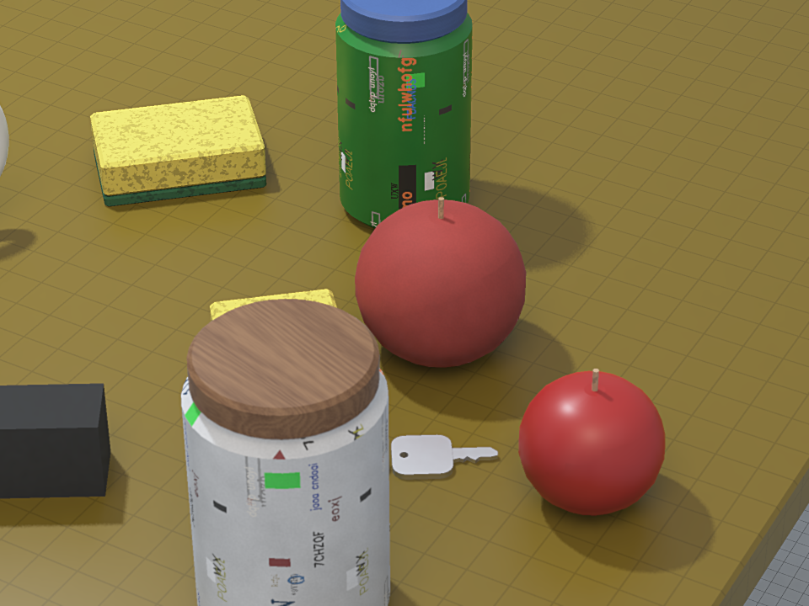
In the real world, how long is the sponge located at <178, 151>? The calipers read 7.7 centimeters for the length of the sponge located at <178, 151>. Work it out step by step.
Physical span ≈ 7.7 cm (as stated)
There's nothing to calculate: the length is 7.7 cm.
